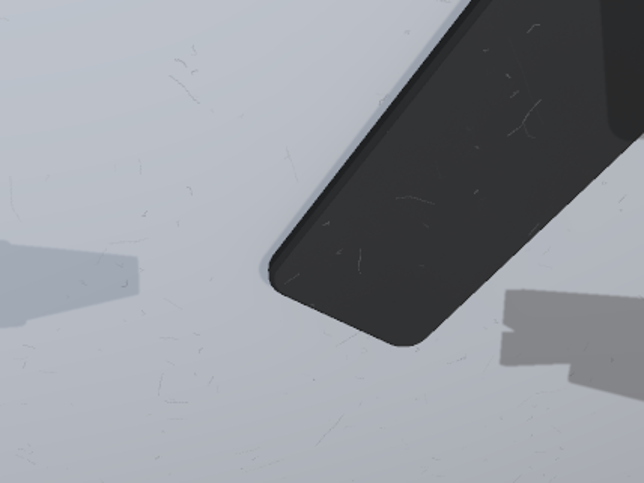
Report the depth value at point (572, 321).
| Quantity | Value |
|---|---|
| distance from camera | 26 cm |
26 cm
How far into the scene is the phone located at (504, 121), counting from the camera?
19.4 cm
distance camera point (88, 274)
22.3 cm
